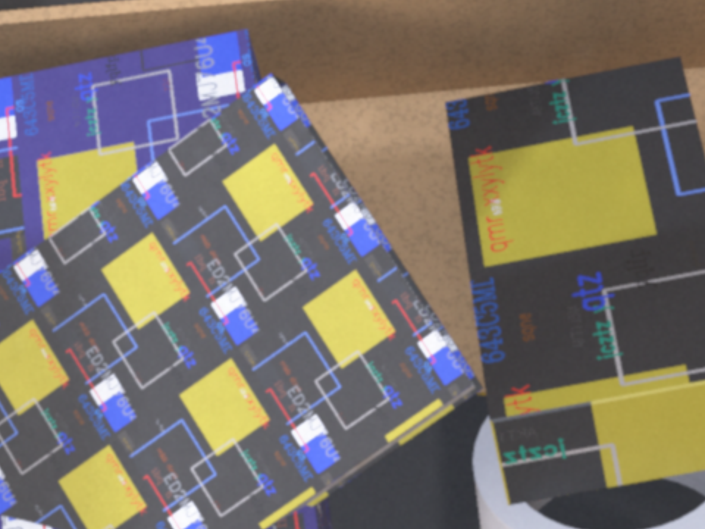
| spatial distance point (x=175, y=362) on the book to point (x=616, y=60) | 28 centimetres. |
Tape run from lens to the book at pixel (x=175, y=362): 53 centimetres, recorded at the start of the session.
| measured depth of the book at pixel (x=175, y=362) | 53 centimetres. |
